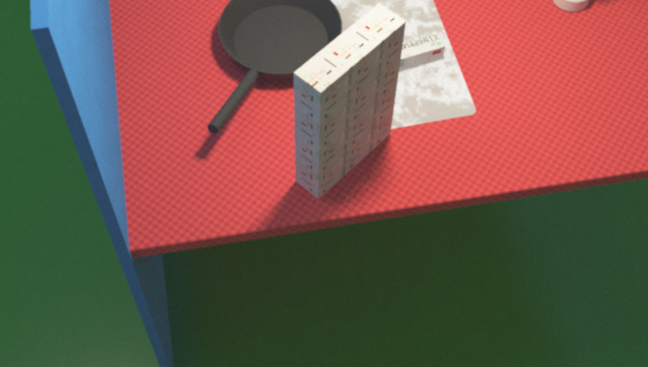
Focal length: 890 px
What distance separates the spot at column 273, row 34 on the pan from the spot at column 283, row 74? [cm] approximately 14 centimetres
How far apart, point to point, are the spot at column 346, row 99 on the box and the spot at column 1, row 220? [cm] approximately 122 centimetres
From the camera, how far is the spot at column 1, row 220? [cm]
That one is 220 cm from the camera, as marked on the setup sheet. 220 centimetres
